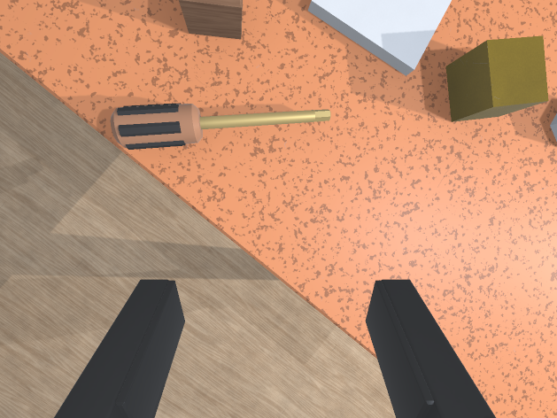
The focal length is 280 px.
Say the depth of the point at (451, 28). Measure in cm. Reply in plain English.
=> The distance from the camera to the point at (451, 28) is 19.9 centimetres.
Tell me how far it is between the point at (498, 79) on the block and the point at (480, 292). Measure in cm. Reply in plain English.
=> Measured in 3D, the distance from the point at (498, 79) on the block to the point at (480, 292) is 14.5 centimetres.
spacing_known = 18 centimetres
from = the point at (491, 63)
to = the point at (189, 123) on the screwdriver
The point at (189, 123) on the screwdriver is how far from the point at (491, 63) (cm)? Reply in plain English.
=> The point at (189, 123) on the screwdriver and the point at (491, 63) are 18 centimetres apart.
